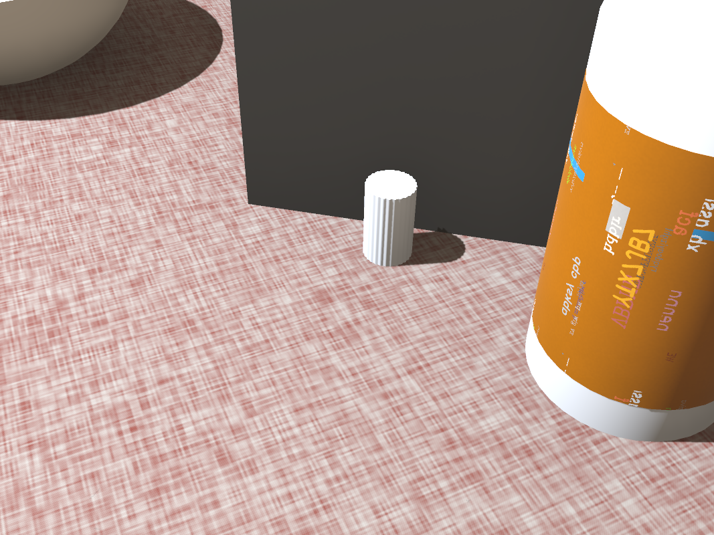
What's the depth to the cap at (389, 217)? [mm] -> 282 millimetres
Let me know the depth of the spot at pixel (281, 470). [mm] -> 228 millimetres
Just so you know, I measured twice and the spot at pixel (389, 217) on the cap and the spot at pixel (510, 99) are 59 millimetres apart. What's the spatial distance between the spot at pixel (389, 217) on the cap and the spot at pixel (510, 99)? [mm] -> 59 millimetres
